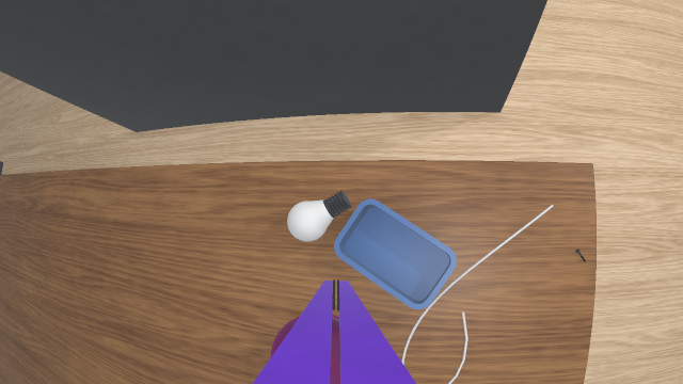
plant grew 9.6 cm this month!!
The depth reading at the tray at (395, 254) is 42.2 cm.
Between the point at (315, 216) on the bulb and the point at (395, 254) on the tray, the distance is 10.9 cm.
